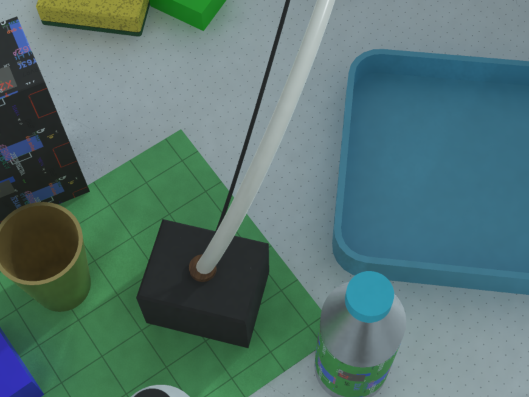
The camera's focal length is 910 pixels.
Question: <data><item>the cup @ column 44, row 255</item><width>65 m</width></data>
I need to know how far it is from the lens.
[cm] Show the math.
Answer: 65 m can't be right, so I'll go by the picture.
Real size ≈ 6.5 cm
Edge pixels: (21, 288), (76, 219)
Size in pixels = √((76 − 21)² + (288 − 219)²) = 88 px
Depth = focal length × real size ÷ size in pixels = 910 × 6.5 ÷ 88 = 67.2 cm
